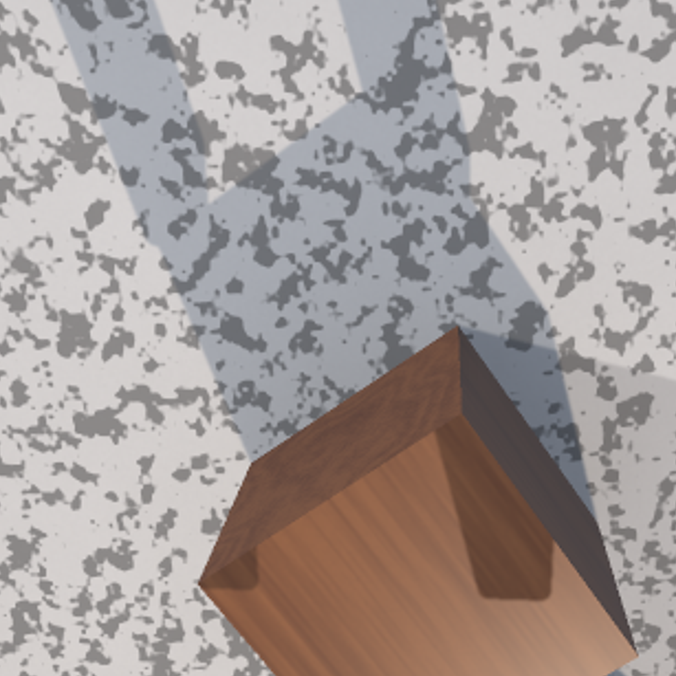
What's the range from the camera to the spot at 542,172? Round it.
6 inches.
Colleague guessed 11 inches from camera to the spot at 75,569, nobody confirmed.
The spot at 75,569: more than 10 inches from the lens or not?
no
